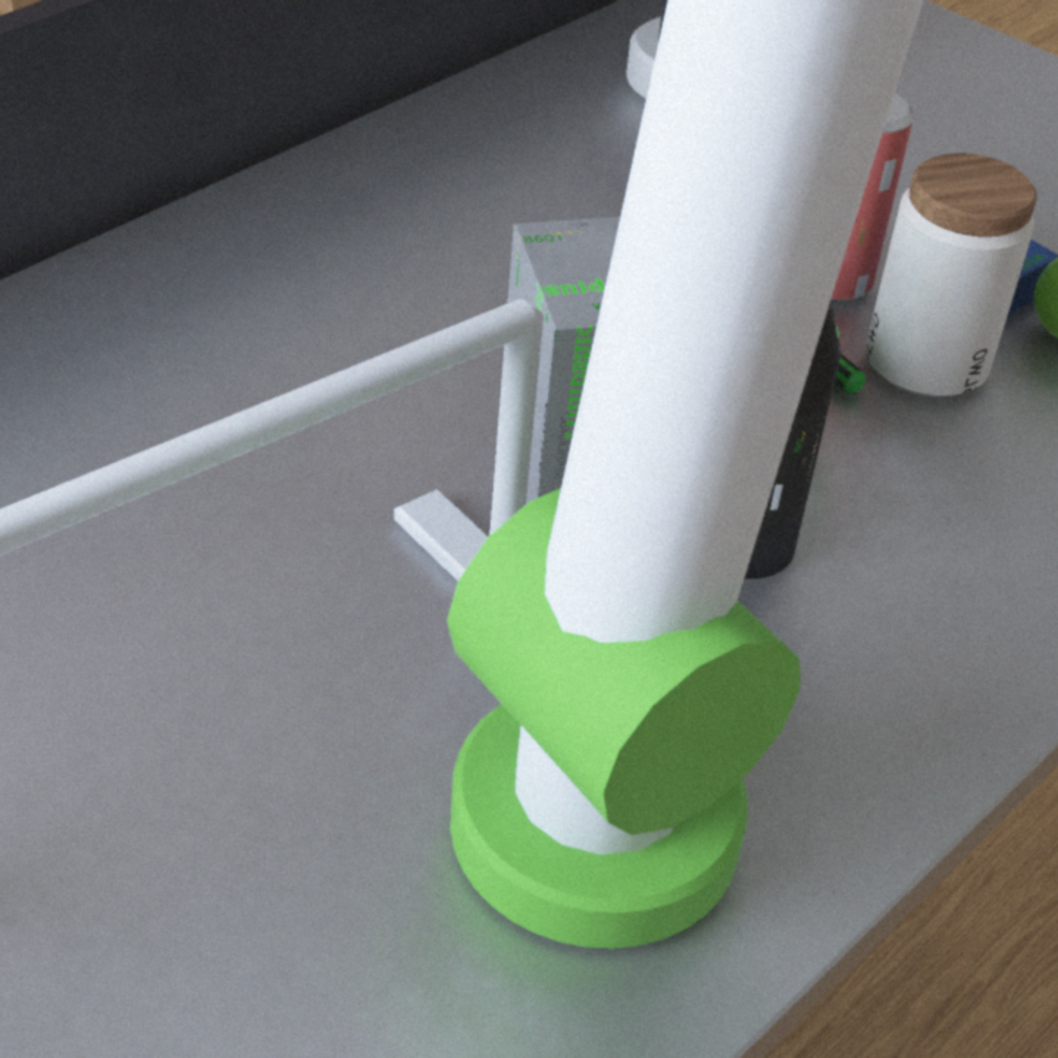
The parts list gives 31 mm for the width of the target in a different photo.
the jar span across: 76 mm
